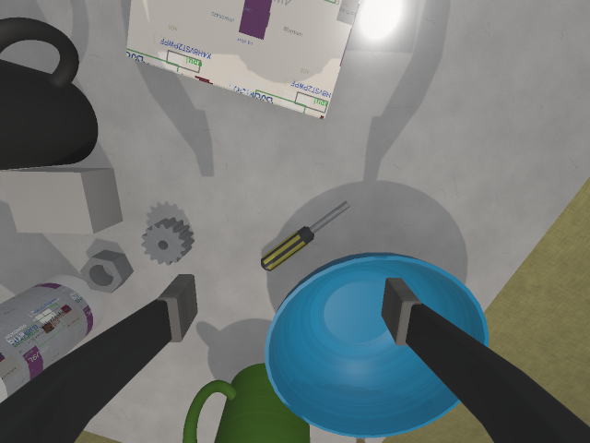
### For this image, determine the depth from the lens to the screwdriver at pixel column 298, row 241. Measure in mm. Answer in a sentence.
The screwdriver at pixel column 298, row 241 sits about 220 mm away.

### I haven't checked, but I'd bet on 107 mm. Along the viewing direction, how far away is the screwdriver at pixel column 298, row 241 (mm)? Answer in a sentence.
The camera is 220 mm from the screwdriver at pixel column 298, row 241.

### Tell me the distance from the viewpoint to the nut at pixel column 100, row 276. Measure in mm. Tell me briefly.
239 mm or so.

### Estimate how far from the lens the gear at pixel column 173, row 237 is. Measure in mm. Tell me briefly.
Looks like 214 mm.

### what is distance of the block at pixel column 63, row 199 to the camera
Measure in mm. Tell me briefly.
Roughly 191 mm.

